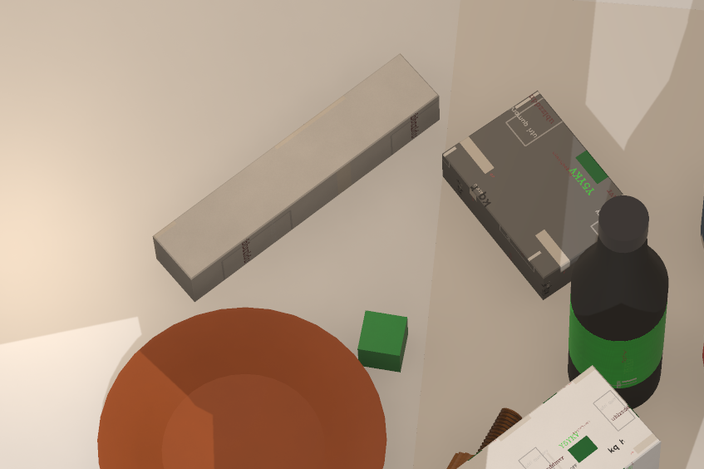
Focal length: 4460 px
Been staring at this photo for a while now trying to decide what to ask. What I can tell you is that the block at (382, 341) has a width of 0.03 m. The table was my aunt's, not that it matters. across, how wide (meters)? The width across the block at (382, 341) works out to 0.03 m.
